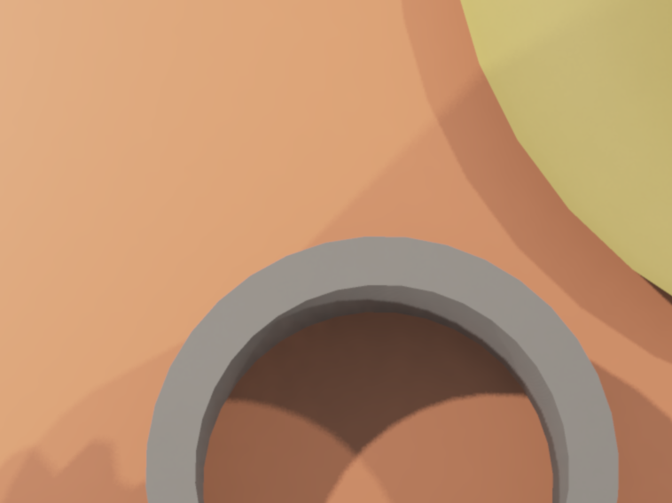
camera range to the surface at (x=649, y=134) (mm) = 730
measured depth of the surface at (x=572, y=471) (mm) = 684
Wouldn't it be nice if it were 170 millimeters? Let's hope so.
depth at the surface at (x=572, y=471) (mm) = 684
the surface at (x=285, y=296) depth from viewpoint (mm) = 688
